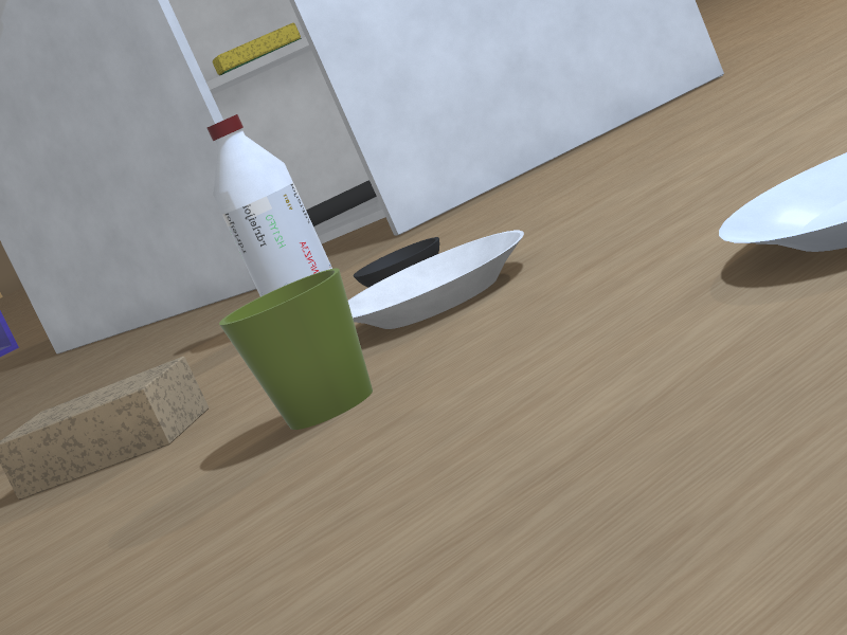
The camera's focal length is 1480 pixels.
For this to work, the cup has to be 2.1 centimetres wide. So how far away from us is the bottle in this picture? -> 129.2 centimetres
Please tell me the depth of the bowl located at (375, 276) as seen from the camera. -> 121.4 centimetres
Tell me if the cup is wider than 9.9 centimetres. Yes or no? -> no
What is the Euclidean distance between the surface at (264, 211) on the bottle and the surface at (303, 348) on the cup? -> 45.7 centimetres
